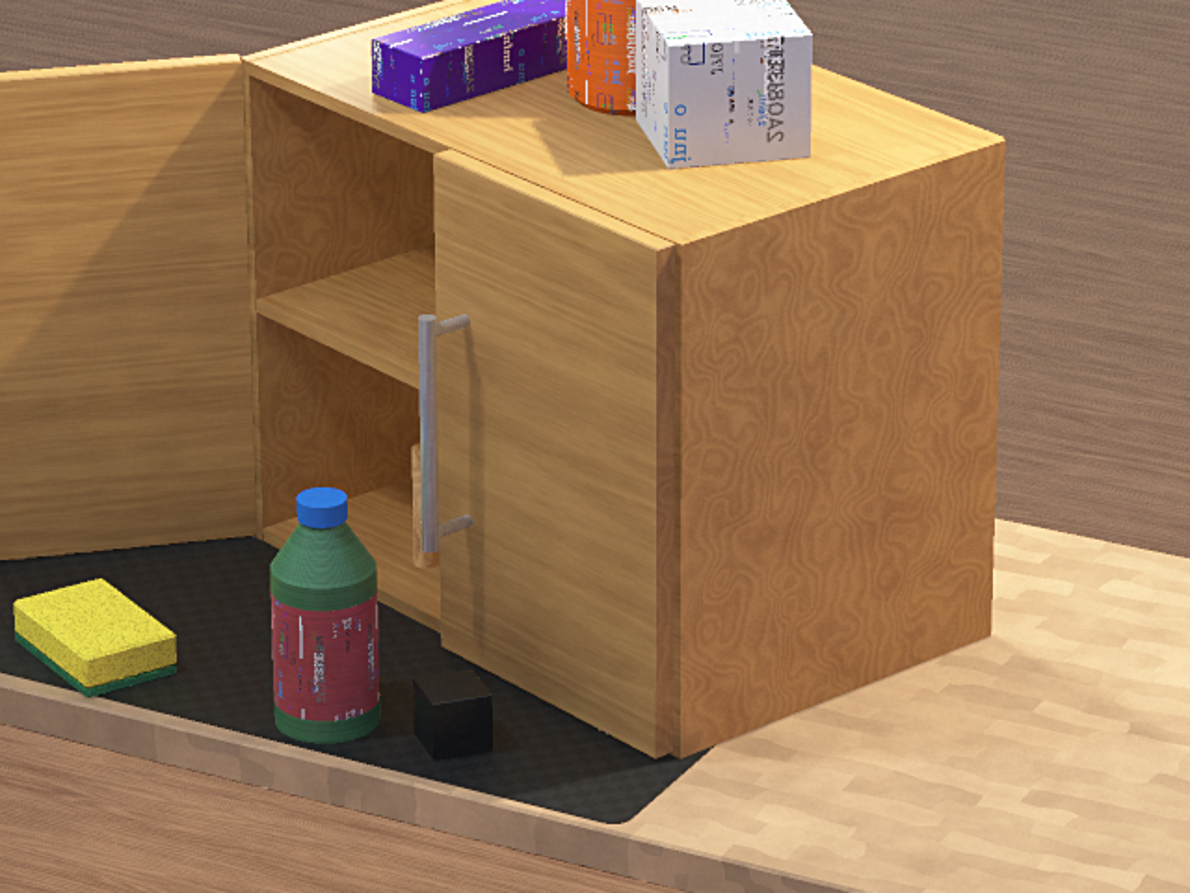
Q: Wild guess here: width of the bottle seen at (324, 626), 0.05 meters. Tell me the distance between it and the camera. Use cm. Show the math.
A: Real span ≈ 6.2 cm
Edges: (271, 617), (375, 614)
Span in pixels = √((375 - 271)² + (617 - 614)²) = 104 px
Focal length ≈ 5460 px
Distance from the camera = focal length × real span / span in pixels = 5460 × 6.2 / 104 = 325.5 cm
